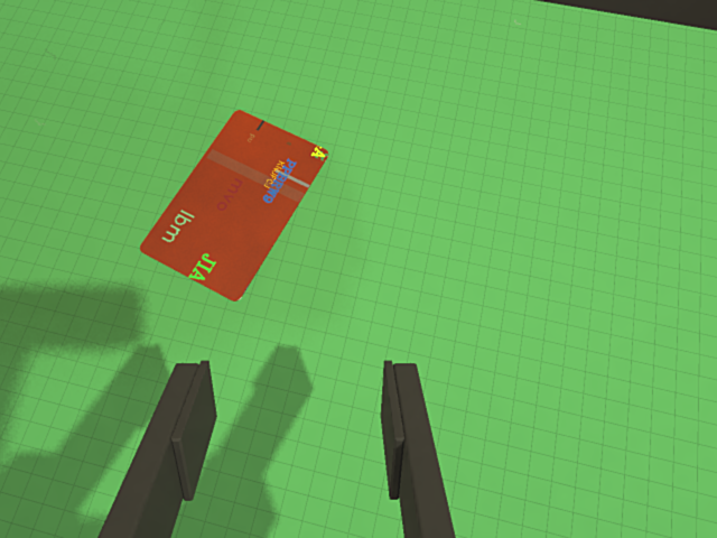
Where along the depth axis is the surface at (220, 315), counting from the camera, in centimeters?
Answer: 21.4 centimetres
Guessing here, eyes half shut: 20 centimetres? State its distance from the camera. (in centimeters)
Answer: 21.4 centimetres
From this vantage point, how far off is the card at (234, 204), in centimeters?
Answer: 23 centimetres
